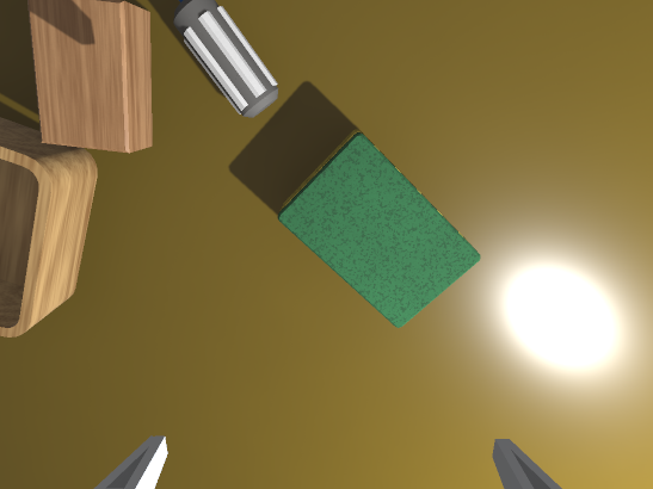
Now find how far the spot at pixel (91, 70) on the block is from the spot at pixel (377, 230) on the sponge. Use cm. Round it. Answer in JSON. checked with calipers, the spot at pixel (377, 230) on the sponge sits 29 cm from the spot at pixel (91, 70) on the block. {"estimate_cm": 29}
